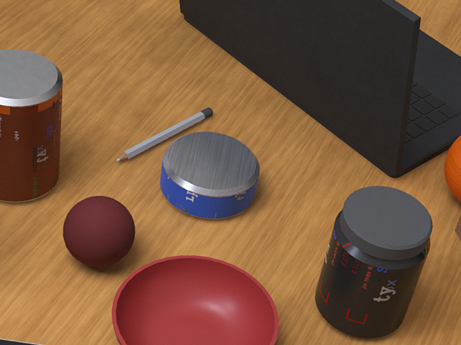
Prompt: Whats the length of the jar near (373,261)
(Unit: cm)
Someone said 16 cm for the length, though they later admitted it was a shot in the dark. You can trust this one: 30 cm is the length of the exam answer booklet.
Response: I'd say 12.1 centimeters.

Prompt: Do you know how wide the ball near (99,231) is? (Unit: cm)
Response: I'd put it at 5.6 centimeters.

